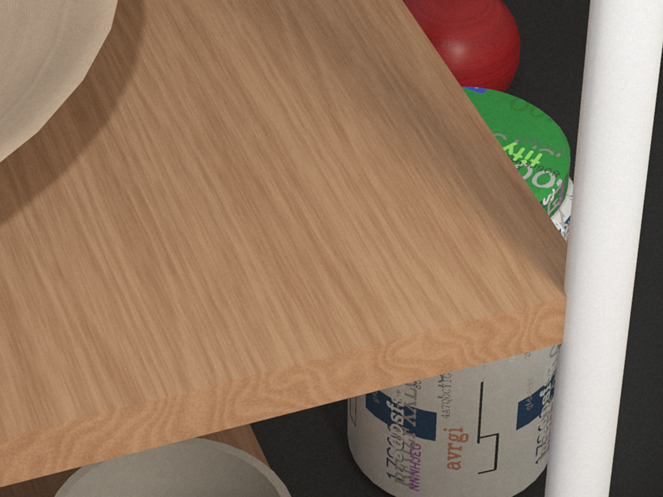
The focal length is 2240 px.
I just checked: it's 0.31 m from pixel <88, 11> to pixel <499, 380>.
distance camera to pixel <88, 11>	0.515 m
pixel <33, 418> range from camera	0.45 m
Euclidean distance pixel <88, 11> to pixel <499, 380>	0.31 m
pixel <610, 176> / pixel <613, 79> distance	0.024 m
